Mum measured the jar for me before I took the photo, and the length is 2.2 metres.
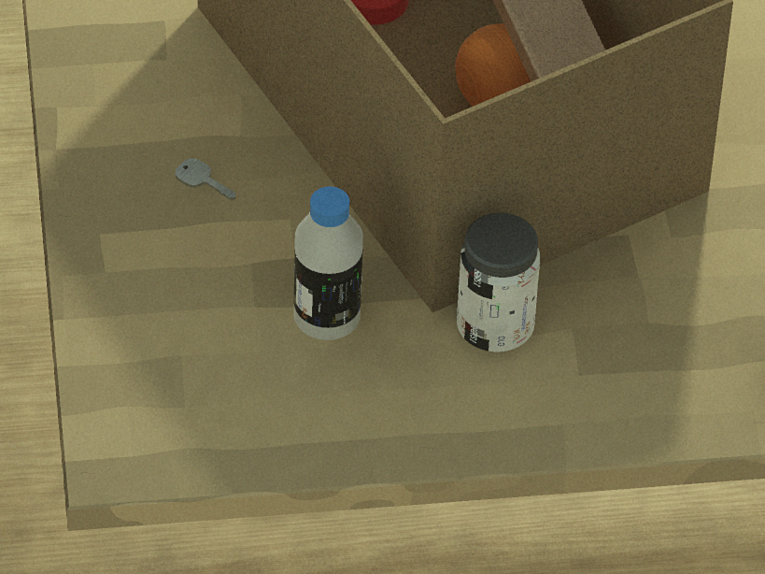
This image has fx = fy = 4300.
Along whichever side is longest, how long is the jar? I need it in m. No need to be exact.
It looks closer to 0.1 metres, so I'd double-check that 2.2 metres.
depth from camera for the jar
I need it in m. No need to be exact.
About 3.3 metres
